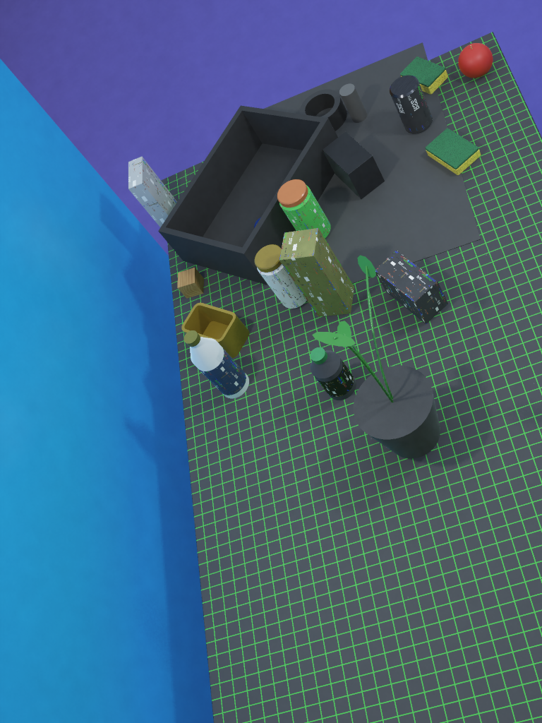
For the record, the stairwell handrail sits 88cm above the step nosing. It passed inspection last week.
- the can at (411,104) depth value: 200cm
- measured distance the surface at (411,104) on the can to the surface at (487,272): 44cm
